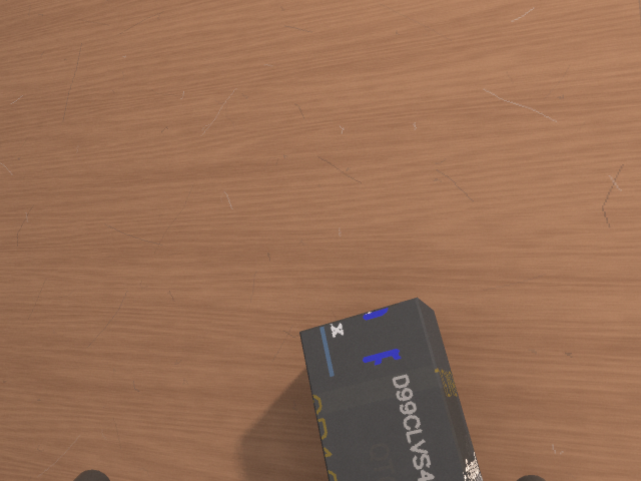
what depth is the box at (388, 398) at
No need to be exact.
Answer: Approx. 7 inches.
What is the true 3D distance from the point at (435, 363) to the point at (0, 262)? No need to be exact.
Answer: Approx. 10 inches.
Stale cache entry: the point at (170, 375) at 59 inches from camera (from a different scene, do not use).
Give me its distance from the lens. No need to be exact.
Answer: Approx. 10 inches.
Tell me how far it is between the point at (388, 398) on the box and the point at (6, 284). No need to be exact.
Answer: Approx. 9 inches.
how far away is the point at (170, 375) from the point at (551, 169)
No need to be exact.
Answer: Approx. 7 inches.
